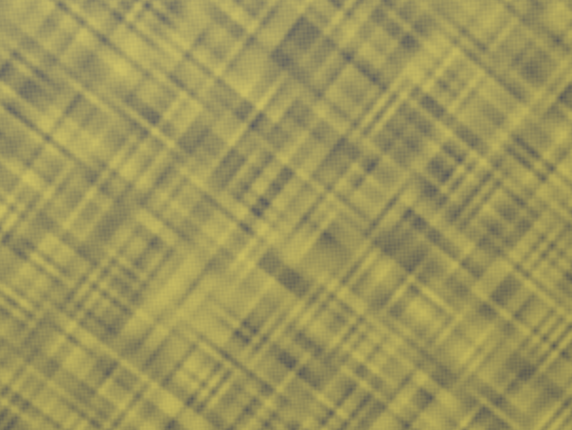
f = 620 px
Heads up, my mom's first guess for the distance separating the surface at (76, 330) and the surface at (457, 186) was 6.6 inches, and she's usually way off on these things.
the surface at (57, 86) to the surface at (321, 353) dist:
5.1 inches
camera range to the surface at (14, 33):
8.6 inches
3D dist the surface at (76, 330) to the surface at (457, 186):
5.7 inches
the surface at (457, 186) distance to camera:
8.4 inches
